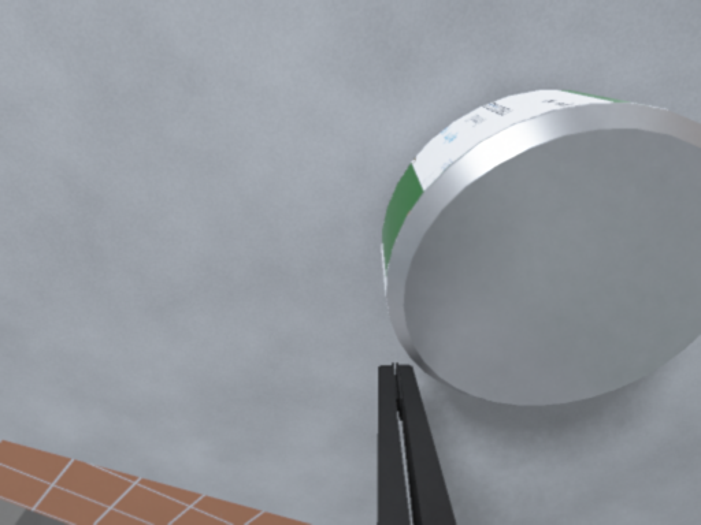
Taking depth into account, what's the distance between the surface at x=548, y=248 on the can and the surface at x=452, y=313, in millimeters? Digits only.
27
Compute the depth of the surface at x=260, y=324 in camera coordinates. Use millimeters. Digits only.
142
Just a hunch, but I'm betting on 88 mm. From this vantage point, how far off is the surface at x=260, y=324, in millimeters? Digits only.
142
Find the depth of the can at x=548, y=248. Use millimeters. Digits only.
84
